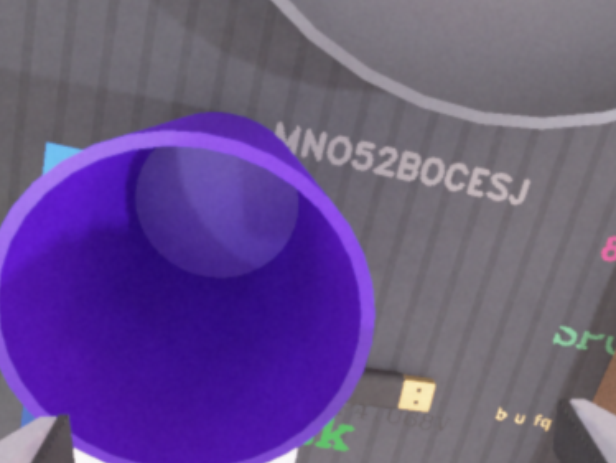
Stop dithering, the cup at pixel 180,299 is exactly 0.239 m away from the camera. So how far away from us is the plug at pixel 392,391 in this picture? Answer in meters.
0.269
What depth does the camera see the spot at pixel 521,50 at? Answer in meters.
0.215
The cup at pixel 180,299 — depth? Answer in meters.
0.239
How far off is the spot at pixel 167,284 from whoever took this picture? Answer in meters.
0.242
